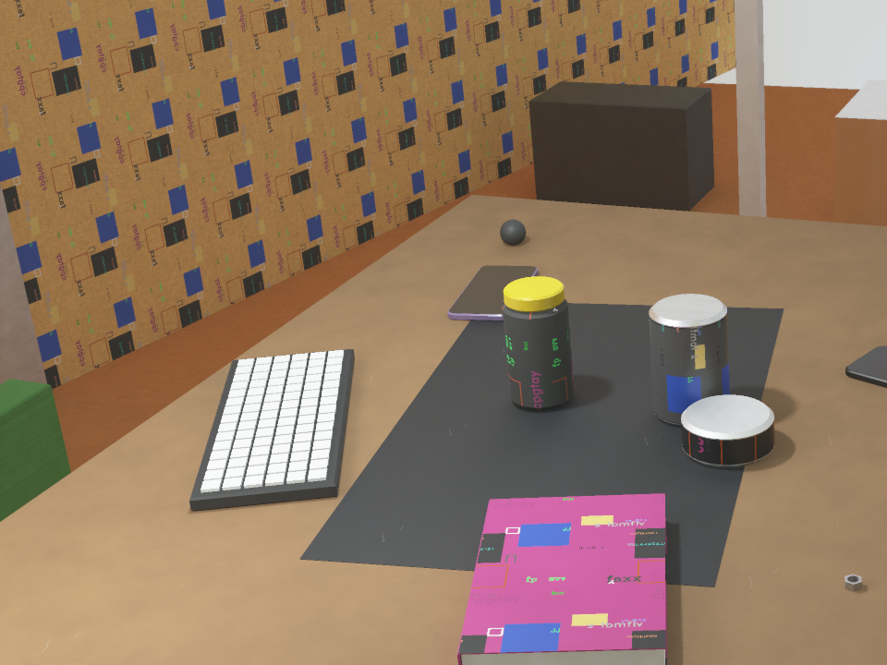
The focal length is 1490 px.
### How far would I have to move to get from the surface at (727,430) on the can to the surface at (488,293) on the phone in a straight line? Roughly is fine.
0.5 metres

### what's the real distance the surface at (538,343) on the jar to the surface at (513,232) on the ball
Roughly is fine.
0.5 metres

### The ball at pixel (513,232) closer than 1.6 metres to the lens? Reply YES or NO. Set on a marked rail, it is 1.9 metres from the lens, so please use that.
NO

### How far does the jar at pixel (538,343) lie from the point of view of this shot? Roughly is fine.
1.4 metres

